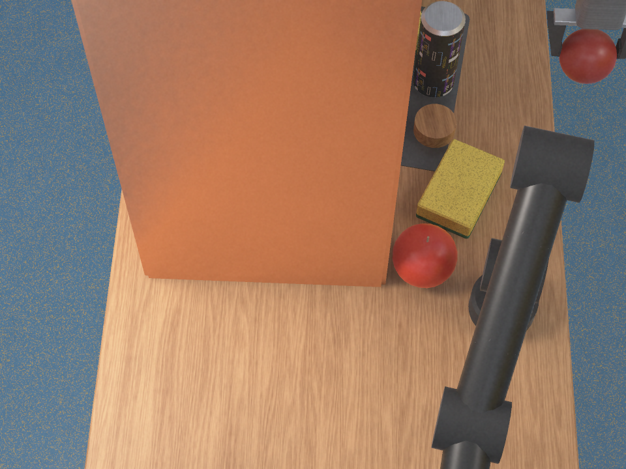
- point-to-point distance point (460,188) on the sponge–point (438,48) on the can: 0.17 m
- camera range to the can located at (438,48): 1.43 m
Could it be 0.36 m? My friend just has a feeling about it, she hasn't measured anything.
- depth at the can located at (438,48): 1.43 m
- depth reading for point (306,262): 1.35 m
